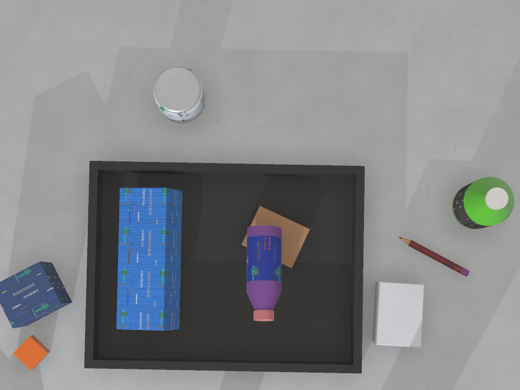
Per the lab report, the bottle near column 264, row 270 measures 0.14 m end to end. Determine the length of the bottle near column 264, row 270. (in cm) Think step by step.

Physical size = 14.0 cm (from the question)
There's nothing to calculate: the length is 14.0 cm.
